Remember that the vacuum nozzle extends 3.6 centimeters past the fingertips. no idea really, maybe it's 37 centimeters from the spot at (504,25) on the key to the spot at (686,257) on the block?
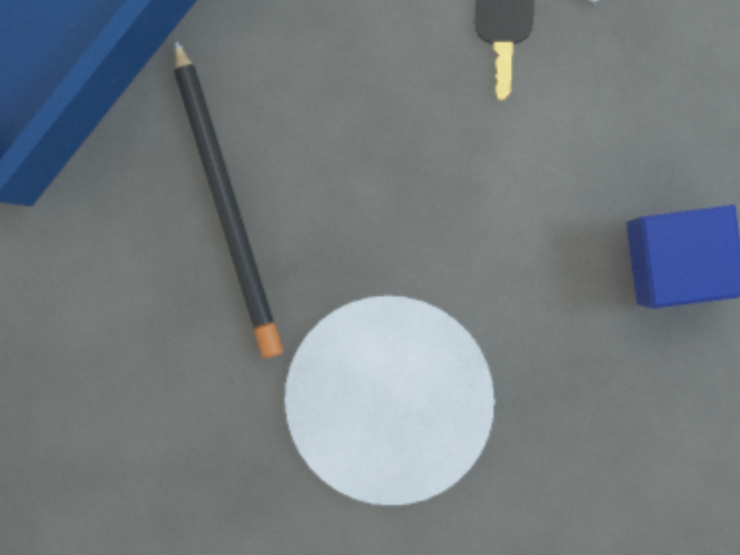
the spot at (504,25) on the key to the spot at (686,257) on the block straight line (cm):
12
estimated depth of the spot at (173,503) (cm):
36
